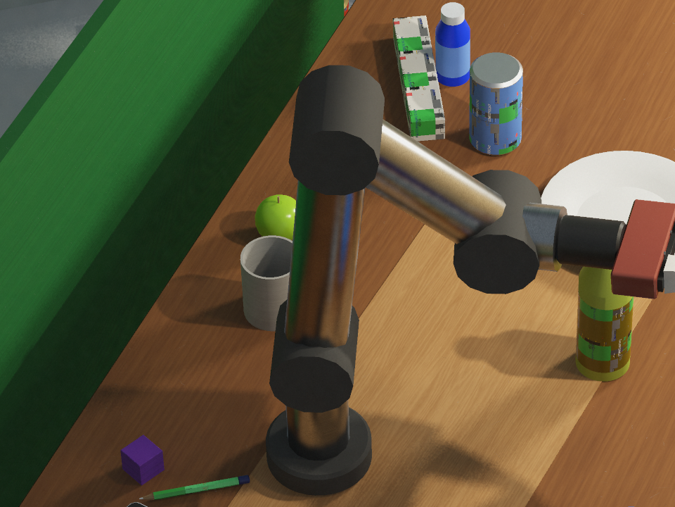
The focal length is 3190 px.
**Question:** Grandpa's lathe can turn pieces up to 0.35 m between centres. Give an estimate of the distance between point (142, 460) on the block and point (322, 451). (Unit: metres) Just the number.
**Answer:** 0.21

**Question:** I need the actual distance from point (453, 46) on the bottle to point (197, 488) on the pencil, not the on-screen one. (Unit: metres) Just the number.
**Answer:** 0.75

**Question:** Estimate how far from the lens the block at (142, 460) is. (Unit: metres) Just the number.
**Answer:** 3.64

